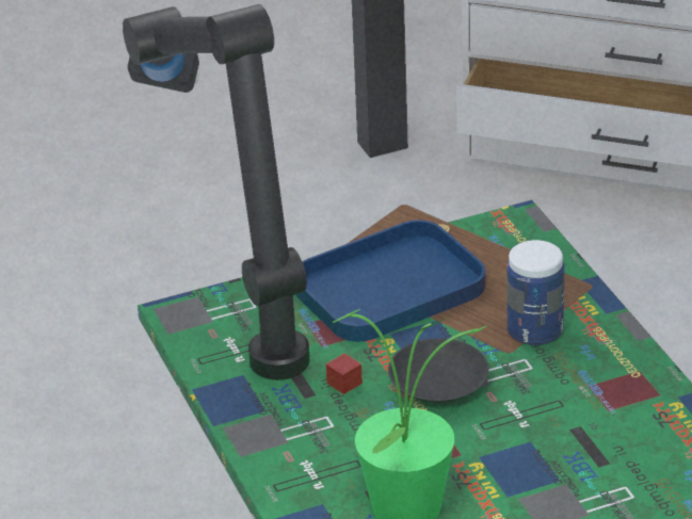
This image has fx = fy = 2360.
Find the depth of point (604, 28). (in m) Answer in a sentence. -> The range from the camera to point (604, 28) is 4.94 meters.
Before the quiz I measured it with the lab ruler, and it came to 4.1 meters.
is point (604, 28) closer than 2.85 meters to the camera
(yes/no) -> no
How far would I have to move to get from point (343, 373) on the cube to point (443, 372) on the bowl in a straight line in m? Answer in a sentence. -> Measured in 3D, the distance from point (343, 373) on the cube to point (443, 372) on the bowl is 0.12 meters.
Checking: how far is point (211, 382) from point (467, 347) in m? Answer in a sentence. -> Measured in 3D, the distance from point (211, 382) to point (467, 347) is 0.31 meters.
